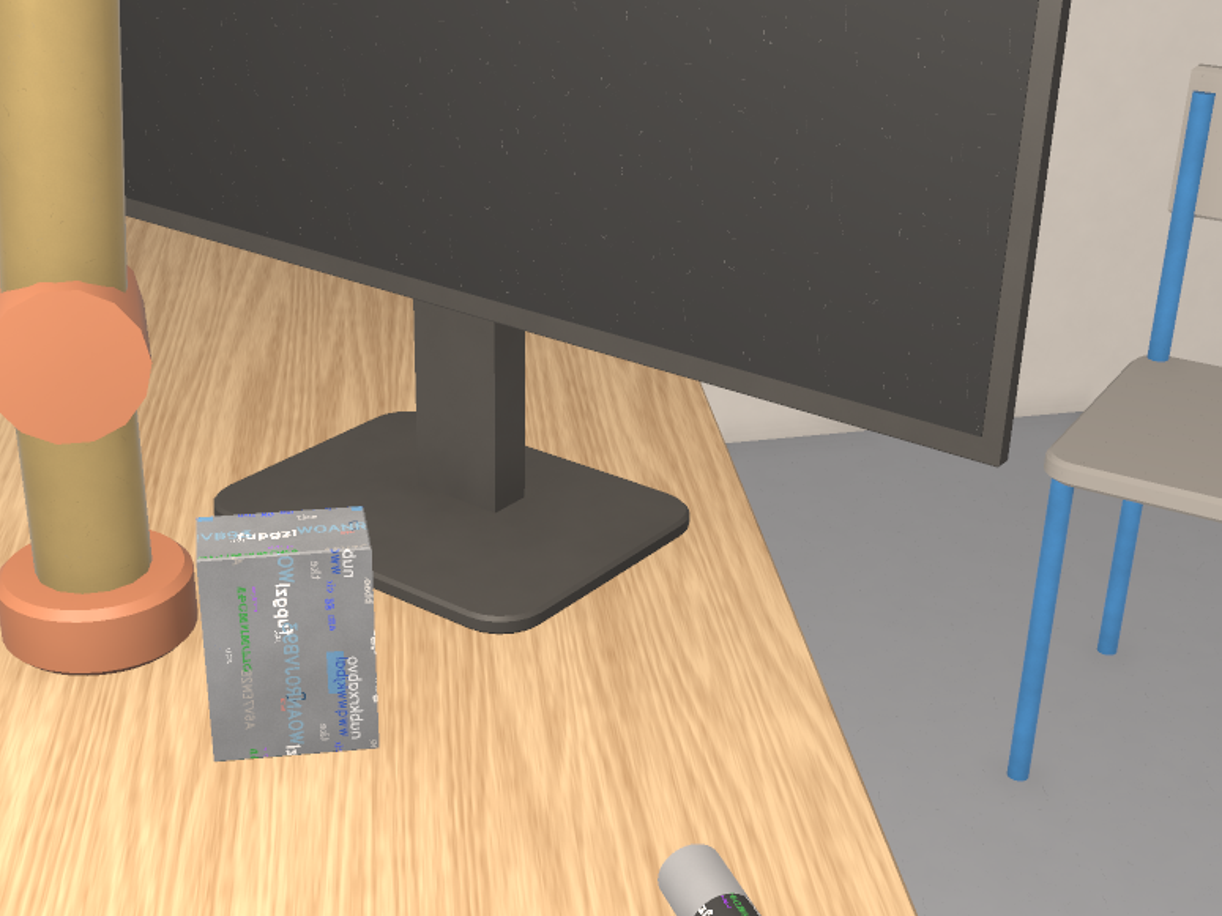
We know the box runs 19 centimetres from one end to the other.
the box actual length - 19 centimetres
